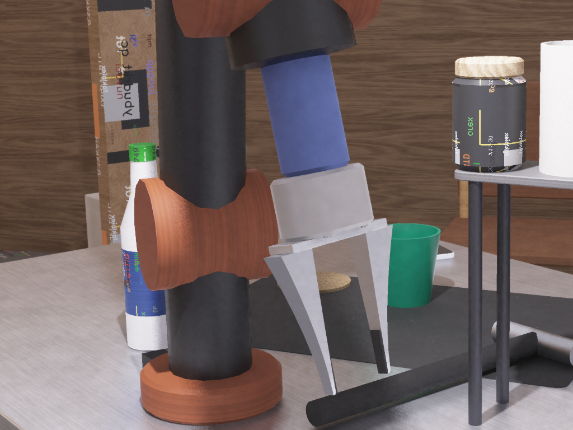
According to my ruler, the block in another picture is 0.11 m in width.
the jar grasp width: 0.06 m
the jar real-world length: 0.1 m
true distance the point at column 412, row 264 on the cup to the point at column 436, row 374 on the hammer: 0.29 m
